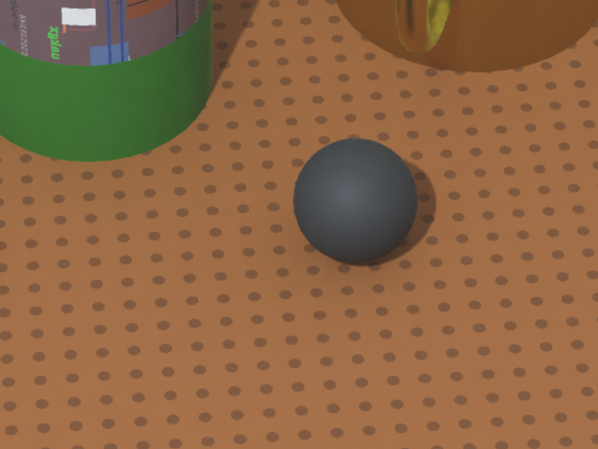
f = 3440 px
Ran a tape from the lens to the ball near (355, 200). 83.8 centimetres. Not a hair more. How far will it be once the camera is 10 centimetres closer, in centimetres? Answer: 73.8 centimetres.
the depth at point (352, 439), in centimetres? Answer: 81.9 centimetres.
